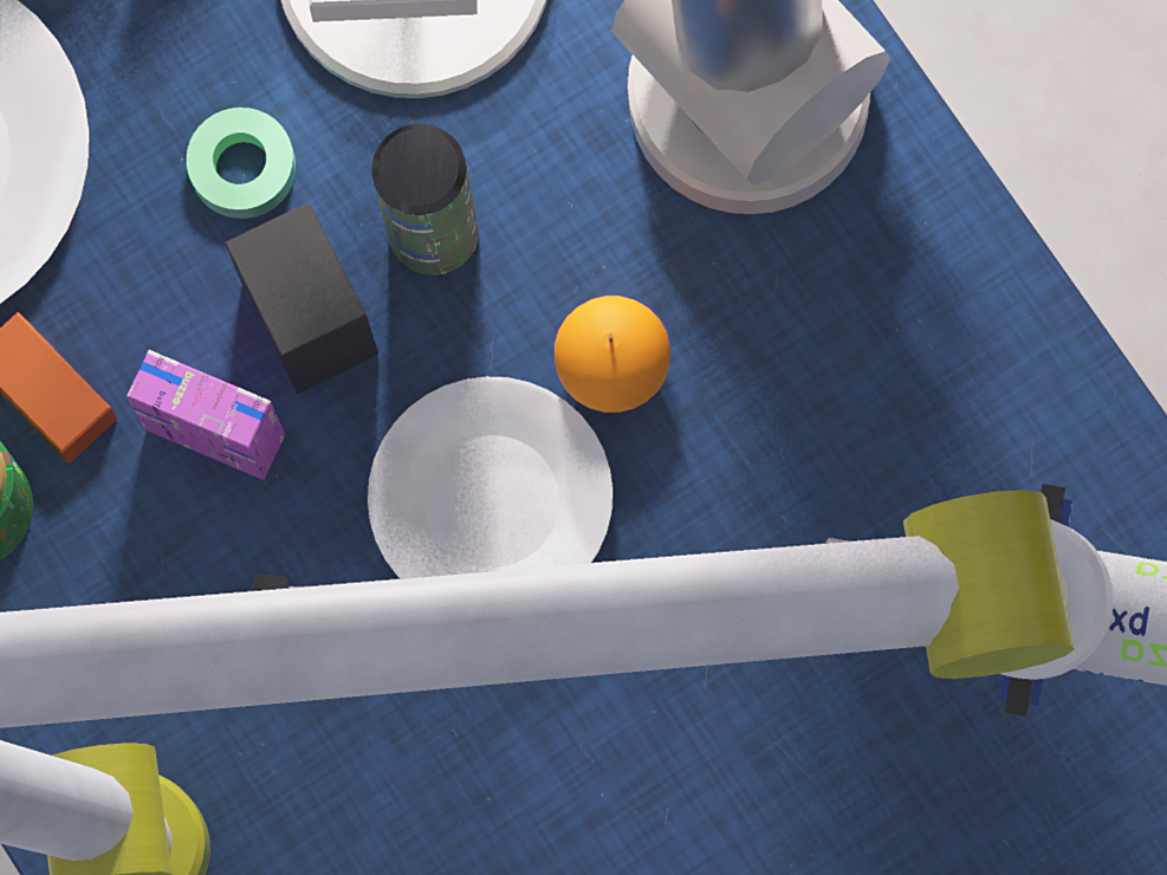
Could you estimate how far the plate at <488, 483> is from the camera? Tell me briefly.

2.37 m.

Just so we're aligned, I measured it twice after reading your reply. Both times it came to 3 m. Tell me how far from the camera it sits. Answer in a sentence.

The depth is 3 m.

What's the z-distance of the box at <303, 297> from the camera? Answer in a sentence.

The camera is 2.92 m from the box at <303, 297>.

